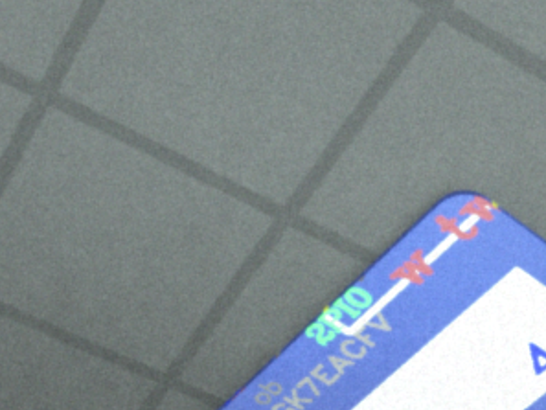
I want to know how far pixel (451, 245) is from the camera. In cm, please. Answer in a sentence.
The depth at pixel (451, 245) is 10.7 cm.

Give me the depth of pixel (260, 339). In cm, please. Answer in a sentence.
The distance between the lens and pixel (260, 339) is 11.5 cm.

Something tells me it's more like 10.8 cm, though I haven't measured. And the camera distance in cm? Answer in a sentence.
The depth at pixel (260, 339) is 11.5 cm.

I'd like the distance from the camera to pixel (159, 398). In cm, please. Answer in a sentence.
Pixel (159, 398) has a depth from the camera of 12.1 cm.

